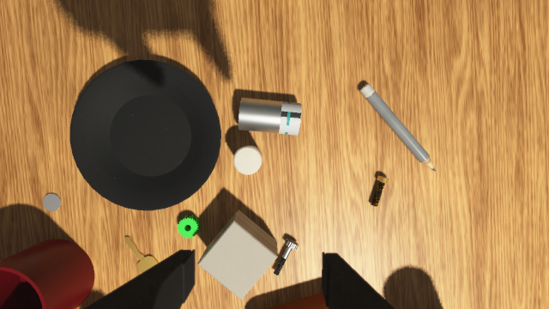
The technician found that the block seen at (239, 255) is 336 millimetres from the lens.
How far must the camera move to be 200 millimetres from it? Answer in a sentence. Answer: That would be 136 millimetres.
